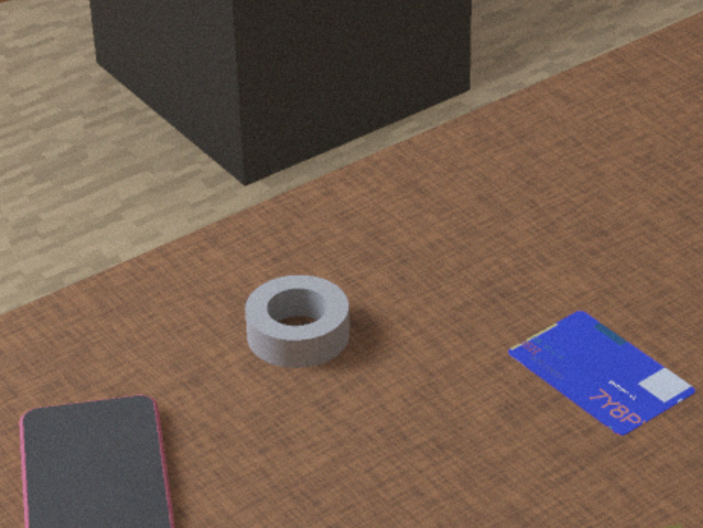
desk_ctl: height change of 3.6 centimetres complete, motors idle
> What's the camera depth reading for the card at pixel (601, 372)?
106.2 centimetres
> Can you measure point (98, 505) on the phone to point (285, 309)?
17.3 centimetres
